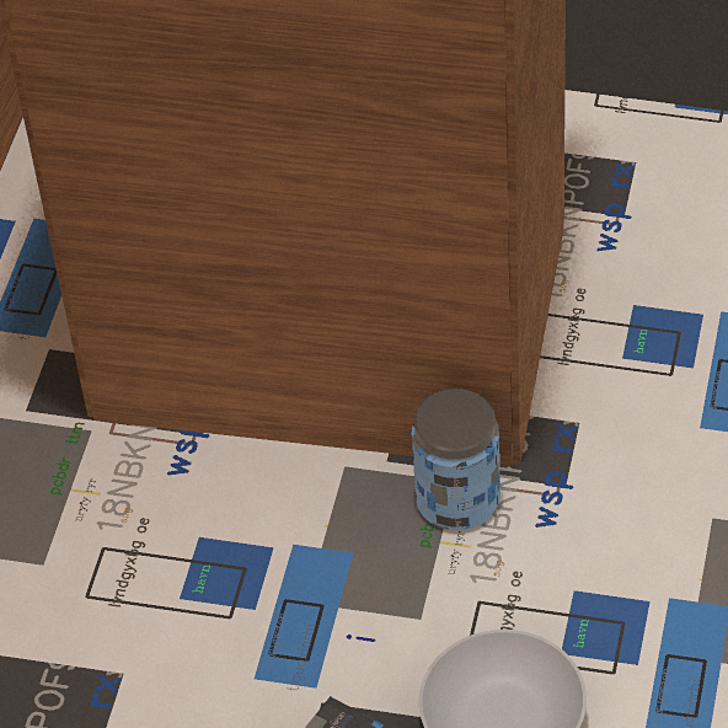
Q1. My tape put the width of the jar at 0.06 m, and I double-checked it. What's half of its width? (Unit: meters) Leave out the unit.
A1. 0.03

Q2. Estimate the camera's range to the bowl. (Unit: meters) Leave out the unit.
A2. 1.87

